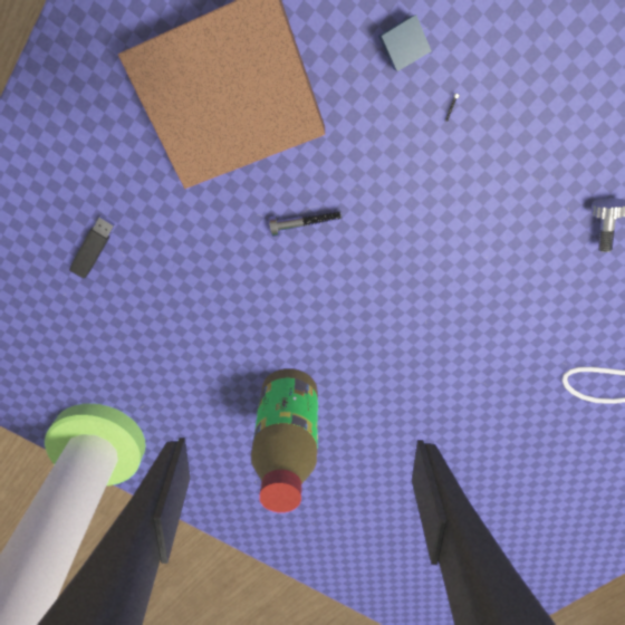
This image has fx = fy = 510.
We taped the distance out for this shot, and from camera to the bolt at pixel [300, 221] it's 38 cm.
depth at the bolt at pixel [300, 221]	38 cm
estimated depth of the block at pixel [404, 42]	31.3 cm
